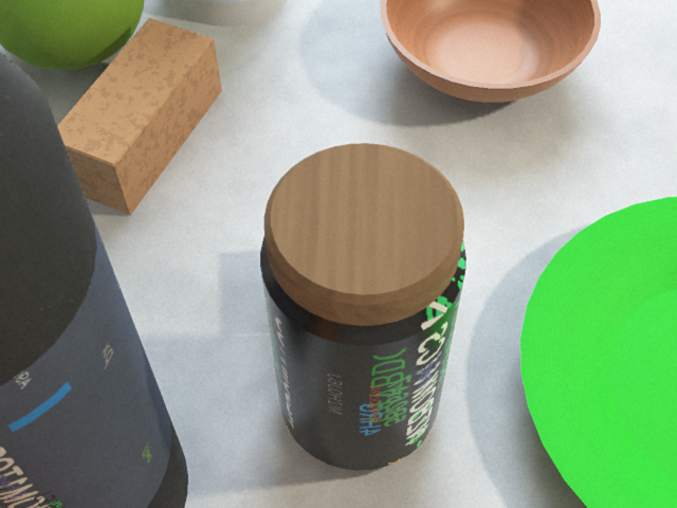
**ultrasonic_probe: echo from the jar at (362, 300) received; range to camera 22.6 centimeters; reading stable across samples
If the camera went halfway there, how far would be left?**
11.3 centimeters

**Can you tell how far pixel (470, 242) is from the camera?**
Approximately 37.3 centimeters

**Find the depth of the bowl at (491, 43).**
Approximately 43.3 centimeters

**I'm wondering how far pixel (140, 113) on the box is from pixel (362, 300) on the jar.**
Approximately 18.1 centimeters

